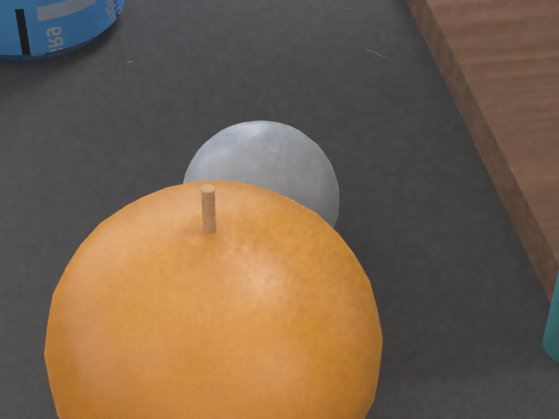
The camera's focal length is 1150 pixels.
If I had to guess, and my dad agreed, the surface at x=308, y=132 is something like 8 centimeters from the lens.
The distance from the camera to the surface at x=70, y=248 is 30.5 centimeters.
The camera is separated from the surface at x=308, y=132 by 34.4 centimeters.
